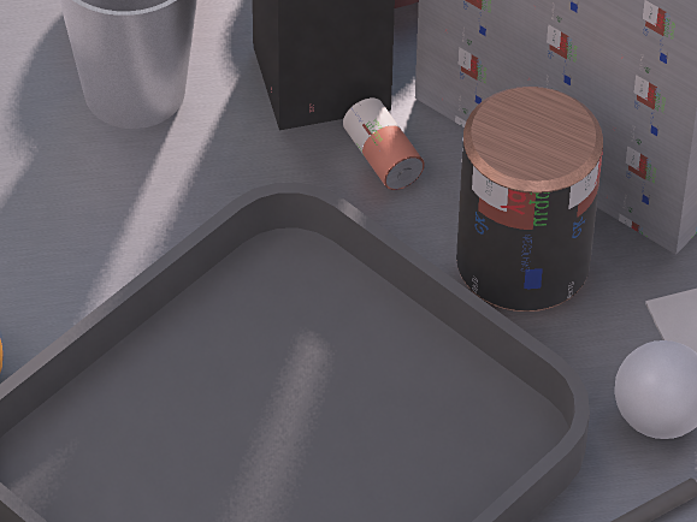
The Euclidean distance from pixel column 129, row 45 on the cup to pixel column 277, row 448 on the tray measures 0.25 m.
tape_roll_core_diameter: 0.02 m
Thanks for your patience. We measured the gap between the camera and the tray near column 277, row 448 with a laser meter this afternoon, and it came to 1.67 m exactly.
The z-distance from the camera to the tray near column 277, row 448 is 1.67 m.
